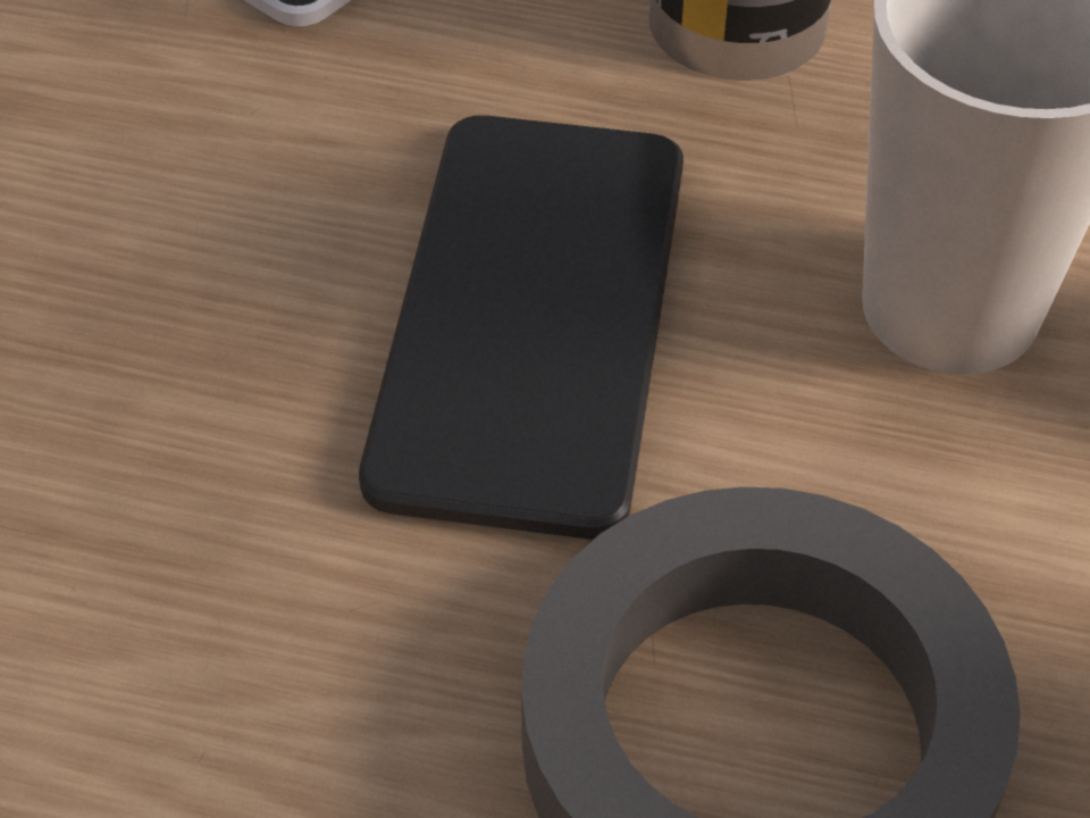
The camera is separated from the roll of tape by 48.6 cm.
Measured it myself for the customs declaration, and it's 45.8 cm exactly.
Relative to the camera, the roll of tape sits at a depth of 45.8 cm.
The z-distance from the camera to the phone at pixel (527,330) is 51.3 cm.
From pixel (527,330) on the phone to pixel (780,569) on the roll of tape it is 9.9 cm.
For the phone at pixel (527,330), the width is 6.6 cm.
